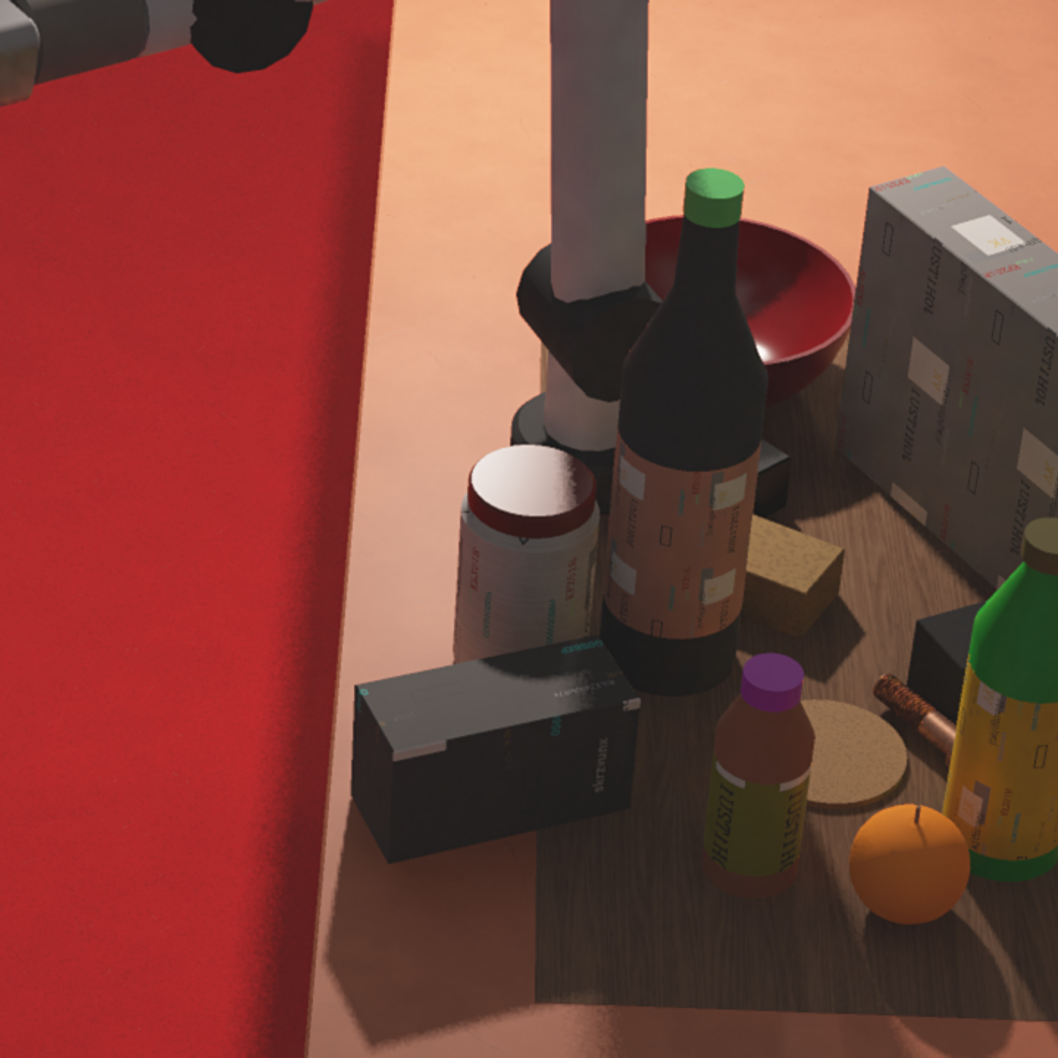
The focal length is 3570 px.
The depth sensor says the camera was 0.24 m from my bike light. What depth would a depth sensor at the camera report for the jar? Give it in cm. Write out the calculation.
Real size ~ 10.7 cm
Edges: (522, 648), (533, 445)
Size in pixels = sqrt((533 - 522)**2 + (648 - 445)**2) = 203 px
Depth = focal length * real size / size in pixels = 3570 * 10.7 / 203 = 188.2 cm
